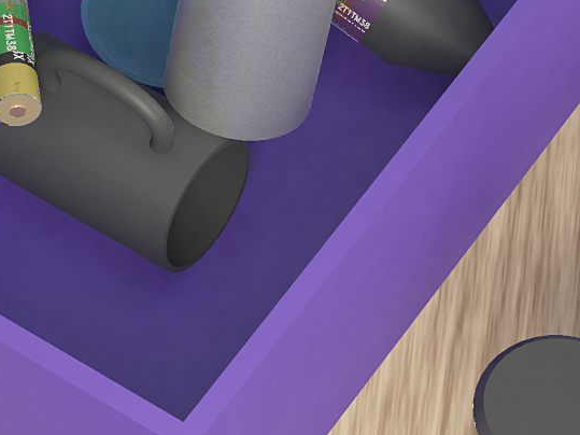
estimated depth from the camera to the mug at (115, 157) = 1.33 m
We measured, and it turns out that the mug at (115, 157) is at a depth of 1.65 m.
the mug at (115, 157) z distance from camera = 1.65 m
